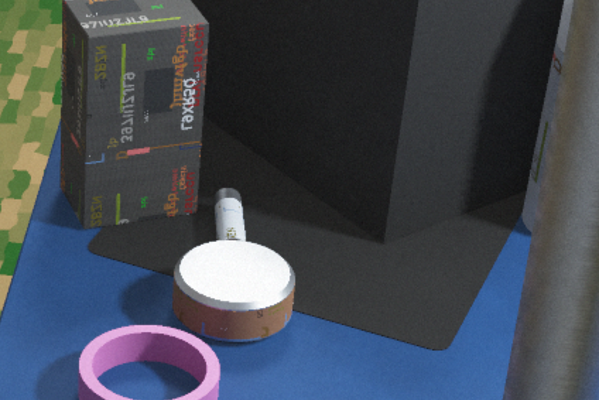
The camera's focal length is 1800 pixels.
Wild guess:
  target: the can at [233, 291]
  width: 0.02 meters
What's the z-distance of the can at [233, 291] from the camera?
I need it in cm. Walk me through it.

True size ≈ 8.3 cm
Endpoints: (173, 291), (293, 291)
Size in pixels = 293 − 173 = 120 px
Depth = focal length × true size ÷ size in pixels = 1800 × 8.3 ÷ 120 = 124.5 cm
